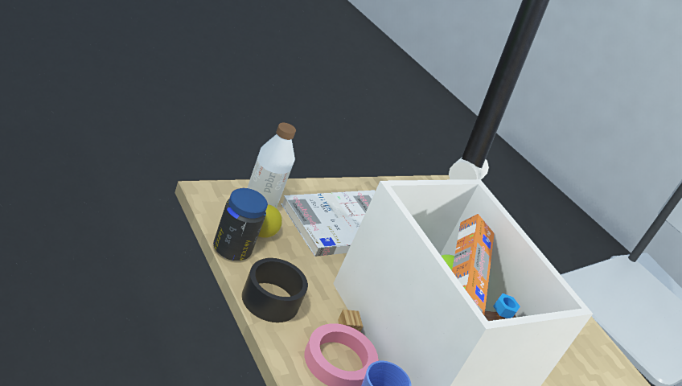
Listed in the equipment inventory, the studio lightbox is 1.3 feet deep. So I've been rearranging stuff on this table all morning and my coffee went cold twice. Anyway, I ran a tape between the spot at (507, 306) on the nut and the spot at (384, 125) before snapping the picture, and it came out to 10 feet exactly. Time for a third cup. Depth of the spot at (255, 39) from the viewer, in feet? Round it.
15 feet
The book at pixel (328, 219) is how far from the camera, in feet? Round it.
5 feet
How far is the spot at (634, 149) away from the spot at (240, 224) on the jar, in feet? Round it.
10 feet
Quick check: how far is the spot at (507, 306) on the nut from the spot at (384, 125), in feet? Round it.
10 feet
